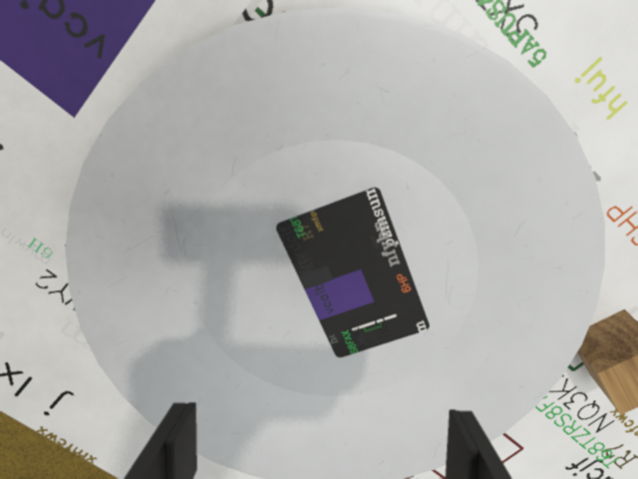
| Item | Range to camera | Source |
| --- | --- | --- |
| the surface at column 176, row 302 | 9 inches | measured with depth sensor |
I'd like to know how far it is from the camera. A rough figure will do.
9 inches.
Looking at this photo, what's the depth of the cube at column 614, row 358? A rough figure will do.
About 9 inches.
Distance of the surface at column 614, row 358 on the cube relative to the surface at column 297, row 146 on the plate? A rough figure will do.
About 7 inches.
